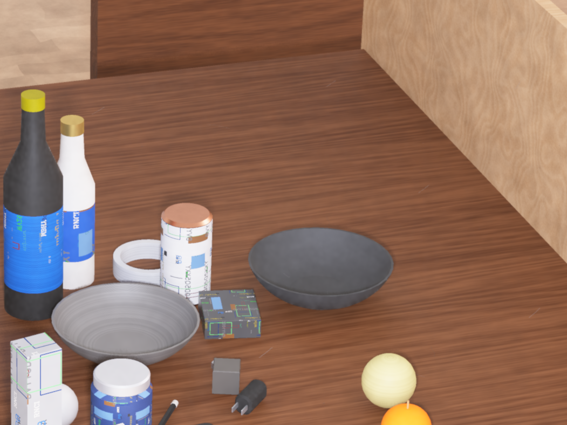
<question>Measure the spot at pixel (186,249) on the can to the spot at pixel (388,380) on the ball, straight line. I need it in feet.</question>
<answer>1.2 ft</answer>
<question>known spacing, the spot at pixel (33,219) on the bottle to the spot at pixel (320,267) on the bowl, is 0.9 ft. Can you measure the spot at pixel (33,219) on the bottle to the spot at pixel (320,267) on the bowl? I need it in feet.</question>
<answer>0.9 ft</answer>
